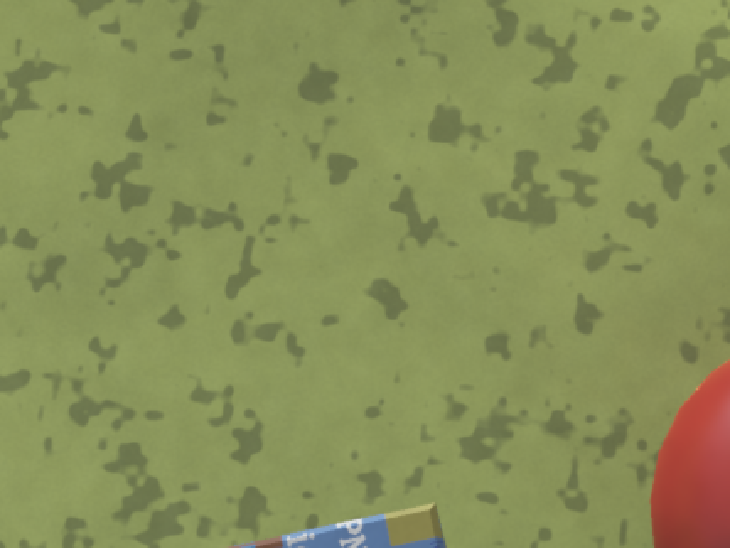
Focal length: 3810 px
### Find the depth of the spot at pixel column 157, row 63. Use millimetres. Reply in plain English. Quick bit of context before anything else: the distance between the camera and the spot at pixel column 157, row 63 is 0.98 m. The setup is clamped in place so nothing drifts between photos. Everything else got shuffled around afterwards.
From what you told me, 980 millimetres.

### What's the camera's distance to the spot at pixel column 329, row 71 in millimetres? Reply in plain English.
976 millimetres from the camera.

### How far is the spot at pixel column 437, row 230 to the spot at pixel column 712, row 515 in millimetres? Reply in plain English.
I get 136 millimetres.

